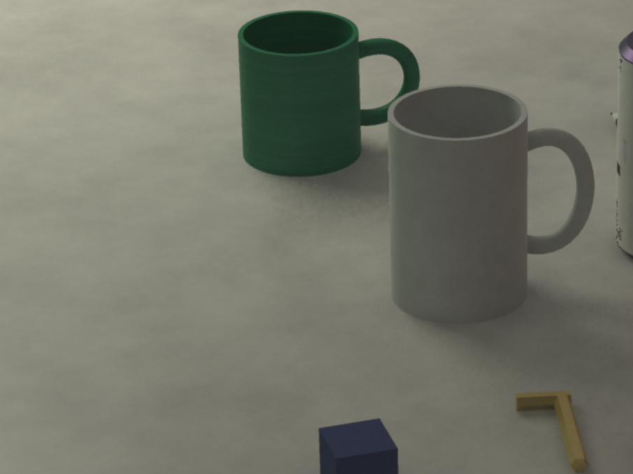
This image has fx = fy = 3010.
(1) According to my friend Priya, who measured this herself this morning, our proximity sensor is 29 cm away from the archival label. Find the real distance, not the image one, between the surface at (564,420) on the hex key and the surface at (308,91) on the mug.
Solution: My estimate is 34 cm.
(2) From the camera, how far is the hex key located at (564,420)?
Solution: About 148 cm.
